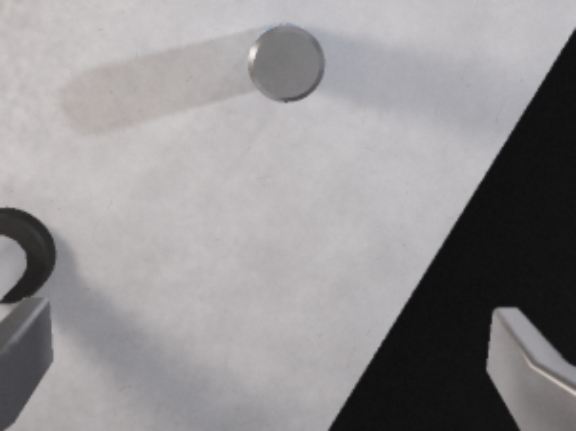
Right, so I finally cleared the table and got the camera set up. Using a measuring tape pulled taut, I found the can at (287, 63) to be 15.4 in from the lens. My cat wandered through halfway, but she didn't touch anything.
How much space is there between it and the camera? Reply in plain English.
That's given as 15.4 in.
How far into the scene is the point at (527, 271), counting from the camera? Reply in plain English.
That's 37.5 in.
